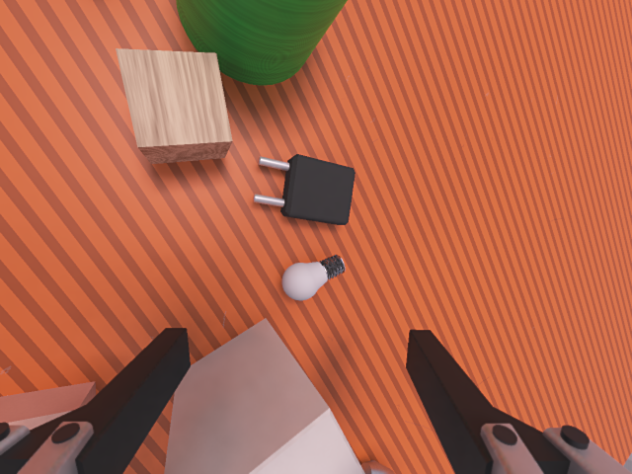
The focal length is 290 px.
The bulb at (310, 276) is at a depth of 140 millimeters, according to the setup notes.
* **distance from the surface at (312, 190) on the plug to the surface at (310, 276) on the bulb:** 43 millimeters
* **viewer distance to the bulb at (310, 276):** 140 millimeters
